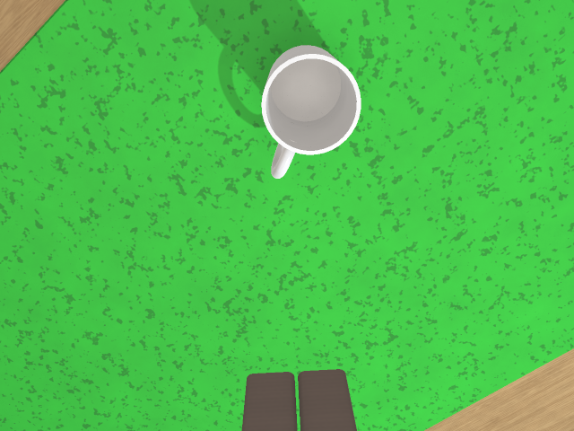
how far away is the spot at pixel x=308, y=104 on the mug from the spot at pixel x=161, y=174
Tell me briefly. roughly 15.9 cm
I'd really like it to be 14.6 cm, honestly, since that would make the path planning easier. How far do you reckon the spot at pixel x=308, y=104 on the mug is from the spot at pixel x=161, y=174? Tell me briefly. About 15.9 cm.
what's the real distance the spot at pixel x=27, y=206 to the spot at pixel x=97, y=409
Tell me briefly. About 27.5 cm, straight-line.
